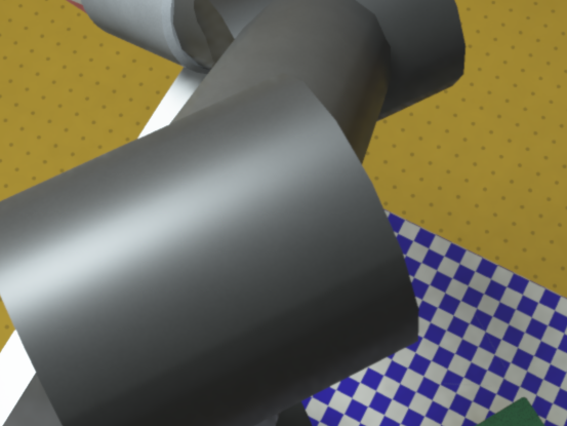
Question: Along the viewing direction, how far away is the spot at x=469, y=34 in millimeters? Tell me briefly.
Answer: Measured from the camera, the spot at x=469, y=34 is 1734 mm away.

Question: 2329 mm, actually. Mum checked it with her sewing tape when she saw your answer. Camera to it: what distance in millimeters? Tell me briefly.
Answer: The camera is separated from the spot at x=469, y=34 by 2329 mm.

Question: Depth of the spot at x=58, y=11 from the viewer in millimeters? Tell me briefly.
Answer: Relative to the camera, the spot at x=58, y=11 sits at a depth of 2347 mm.

